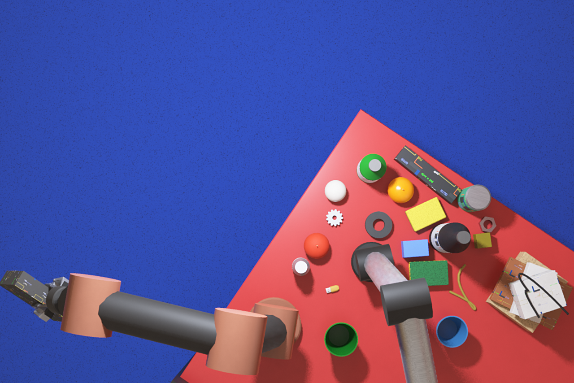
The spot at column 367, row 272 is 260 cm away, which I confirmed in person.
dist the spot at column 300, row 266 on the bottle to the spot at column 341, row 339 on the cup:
28 cm
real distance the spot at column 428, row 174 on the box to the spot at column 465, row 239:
36 cm
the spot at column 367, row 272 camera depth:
260 cm
